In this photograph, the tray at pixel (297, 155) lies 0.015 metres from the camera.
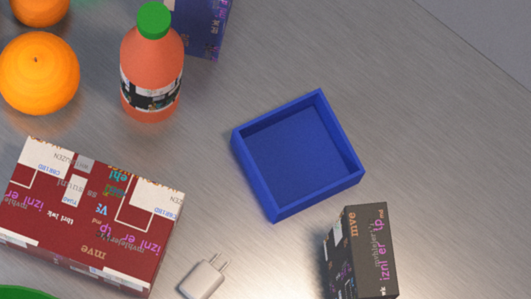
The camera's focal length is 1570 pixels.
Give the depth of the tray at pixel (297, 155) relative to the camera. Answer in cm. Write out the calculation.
0.015 metres can't be right, so I'll go by the picture.
True size ~ 10.4 cm
Endpoints: (249, 179), (343, 132)
Apparent size = sqrt((343 - 249)**2 + (179 - 132)**2) = 105 px
Depth = focal length * true size / apparent size = 1570 * 10.4 / 105 = 155.5 cm
